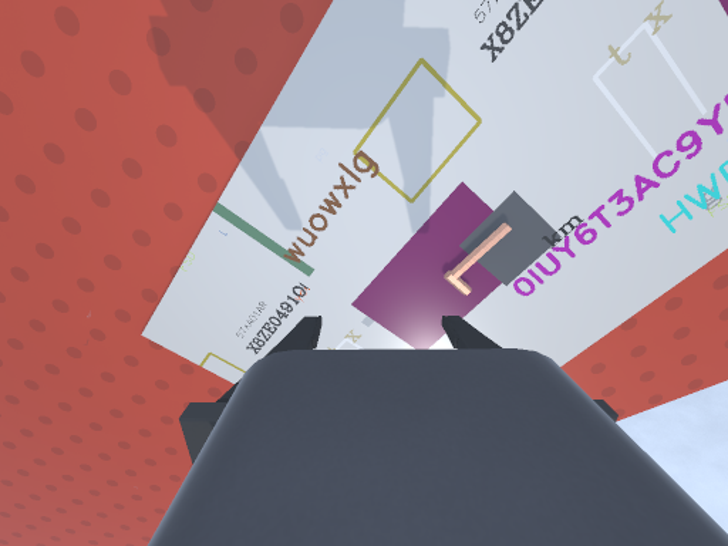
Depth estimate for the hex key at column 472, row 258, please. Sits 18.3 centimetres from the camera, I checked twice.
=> 18.3 centimetres.
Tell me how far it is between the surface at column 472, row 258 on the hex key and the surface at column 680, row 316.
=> About 17.3 centimetres.
